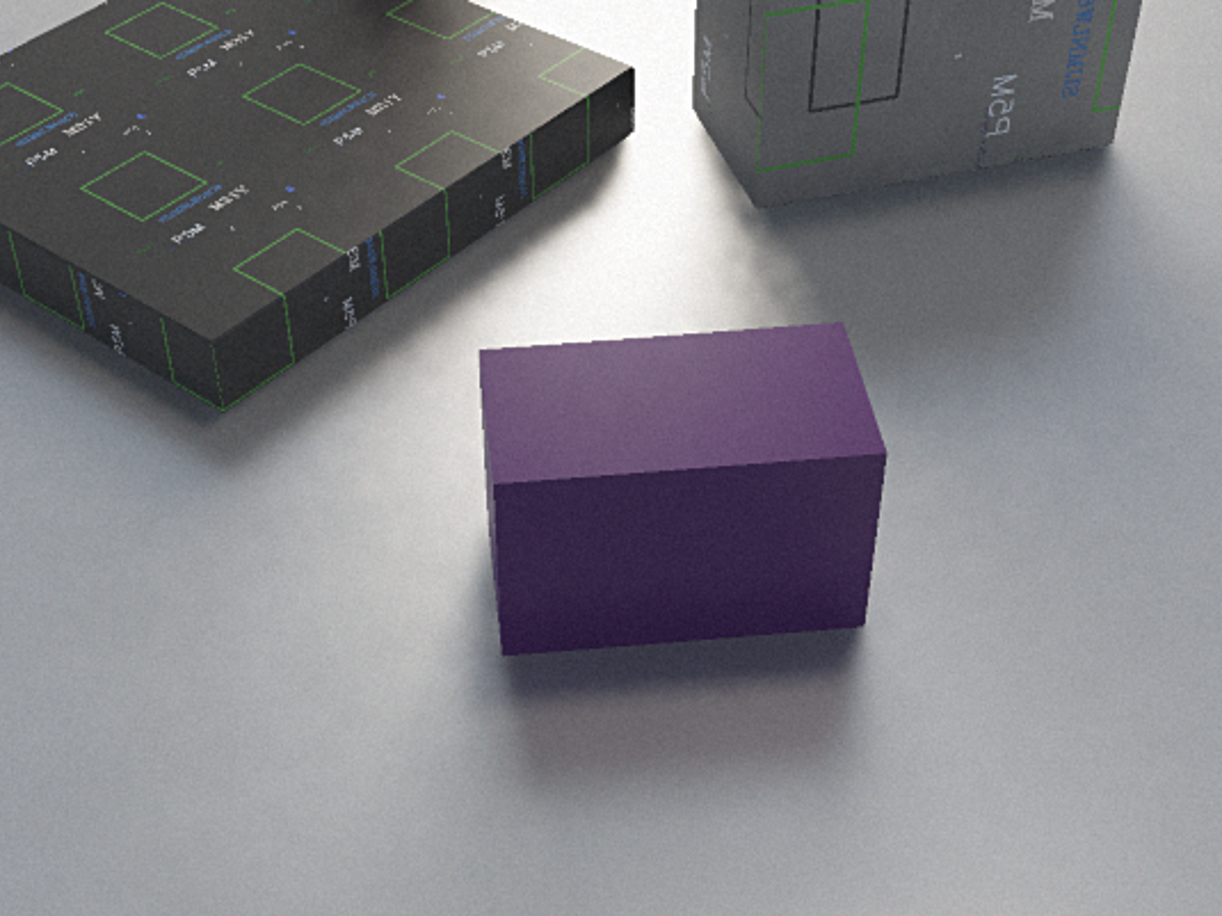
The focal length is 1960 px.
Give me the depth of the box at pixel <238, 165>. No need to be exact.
about 60 centimetres
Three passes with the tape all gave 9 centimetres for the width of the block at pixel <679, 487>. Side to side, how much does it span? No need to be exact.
9 centimetres
